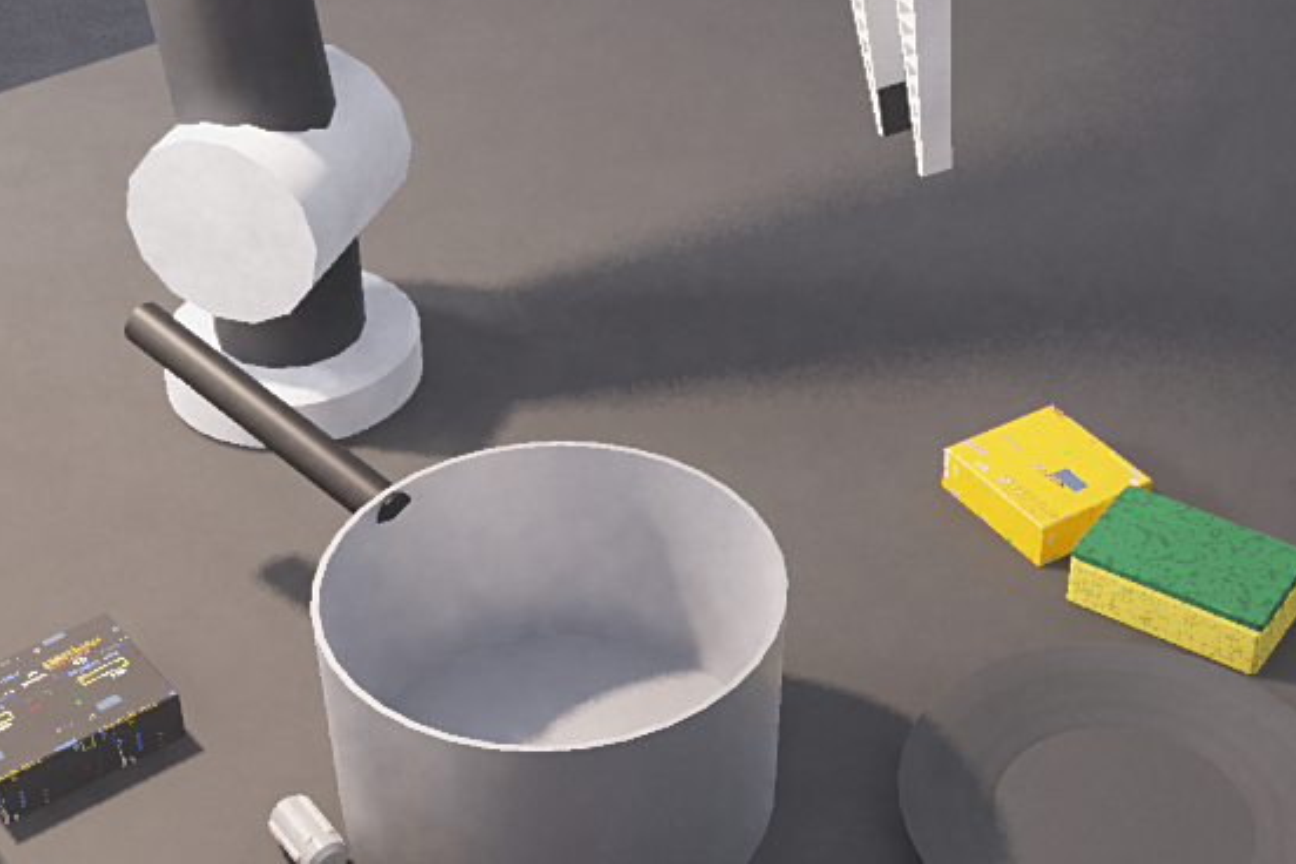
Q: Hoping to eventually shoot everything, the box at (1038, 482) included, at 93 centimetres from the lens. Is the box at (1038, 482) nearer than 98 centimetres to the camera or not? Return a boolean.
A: False
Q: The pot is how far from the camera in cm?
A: ~108.9 centimetres
